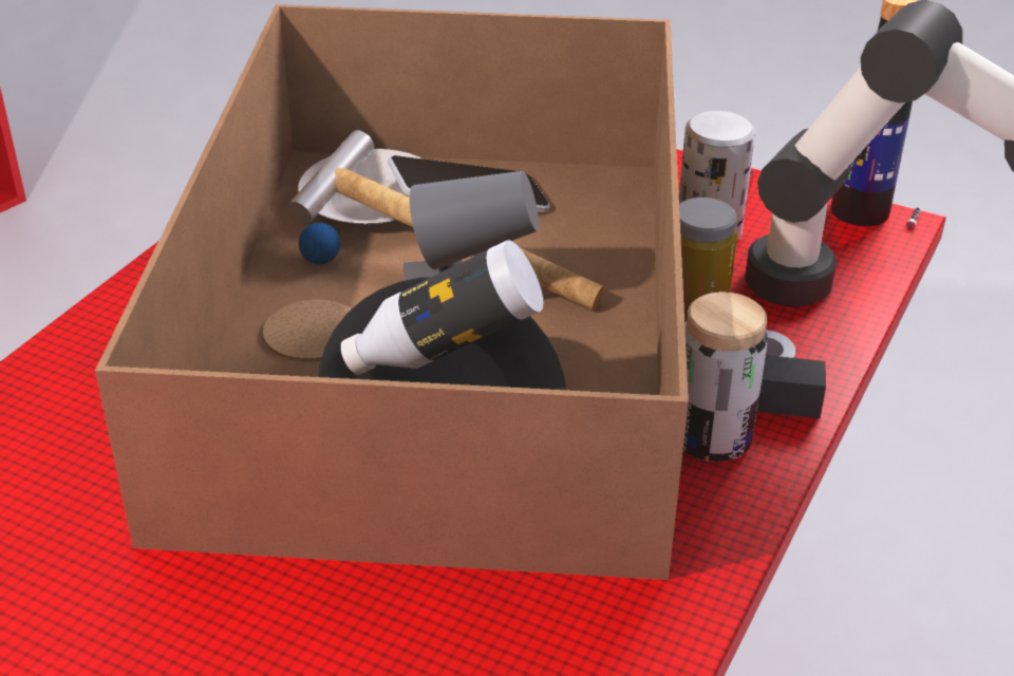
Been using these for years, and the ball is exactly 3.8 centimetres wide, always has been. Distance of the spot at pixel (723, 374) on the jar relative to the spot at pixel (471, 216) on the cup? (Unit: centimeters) 26.9 centimetres
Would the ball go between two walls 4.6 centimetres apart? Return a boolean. true
